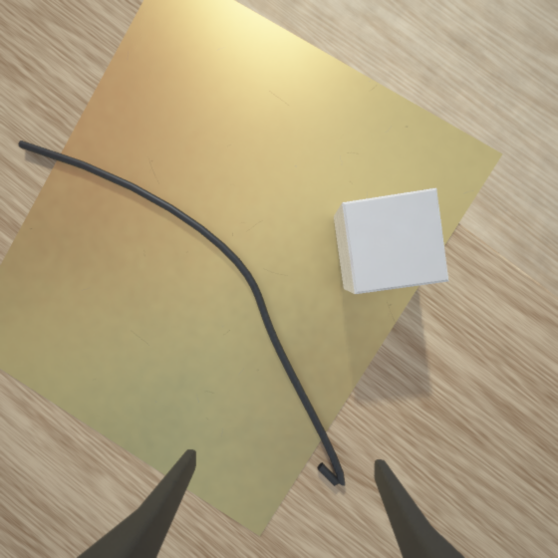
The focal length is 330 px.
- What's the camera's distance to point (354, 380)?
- About 26.8 centimeters.
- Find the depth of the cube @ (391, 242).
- Its depth is about 20.6 centimeters.
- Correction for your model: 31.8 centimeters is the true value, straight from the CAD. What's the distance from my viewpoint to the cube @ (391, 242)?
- 31.8 centimeters from the camera.
